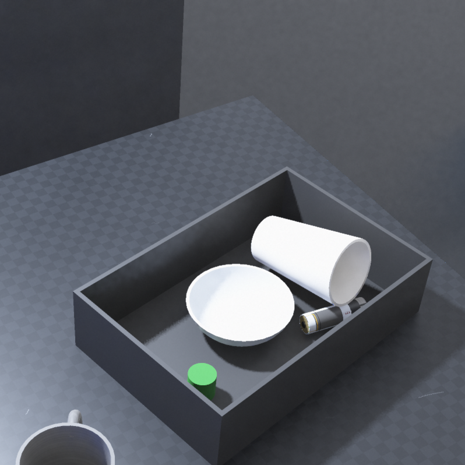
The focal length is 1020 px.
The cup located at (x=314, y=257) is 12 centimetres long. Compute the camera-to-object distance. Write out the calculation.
Physical size ≈ 12.0 cm (given)
Edge pixels: (251, 247), (366, 276)
Size in the image = √((366 - 251)² + (276 - 247)²) = 119 px
Distance = focal length × physical size / size in the image = 1020 × 12.0 / 119 = 102.9 cm
